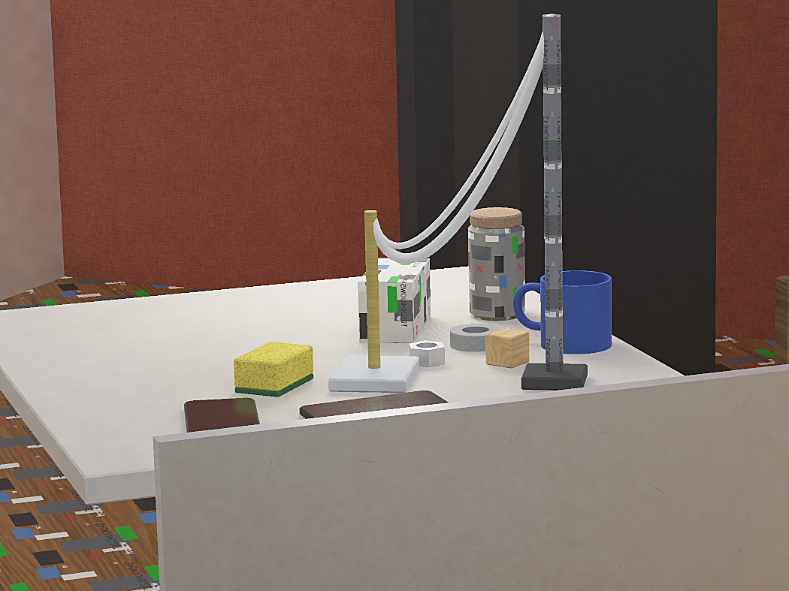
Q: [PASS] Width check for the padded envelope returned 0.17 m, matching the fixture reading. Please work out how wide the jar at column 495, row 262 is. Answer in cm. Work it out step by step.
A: Distance ≈ 315.3 cm
Opposite edges: (469, 263), (524, 263)
Apparent span = 524 - 469 = 55 px
Focal length ≈ 2600 px
Physical span = distance * apparent span / focal length = 315.3 * 55 / 2600 = 6.7 cm
